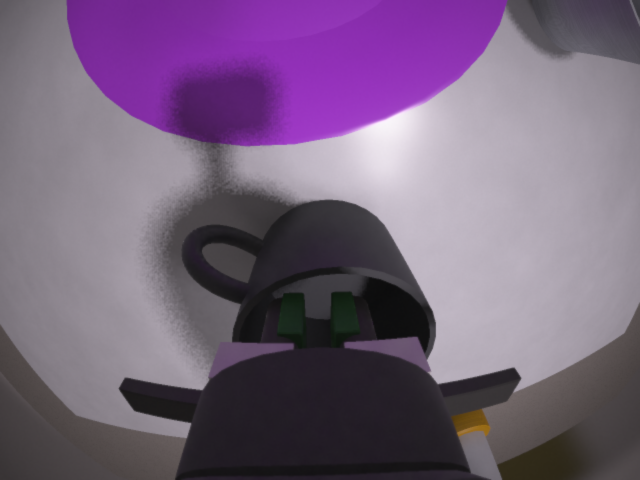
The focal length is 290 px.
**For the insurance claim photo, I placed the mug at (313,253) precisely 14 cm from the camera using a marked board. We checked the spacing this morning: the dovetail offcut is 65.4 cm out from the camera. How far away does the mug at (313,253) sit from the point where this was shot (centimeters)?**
The stated value is 14 cm.

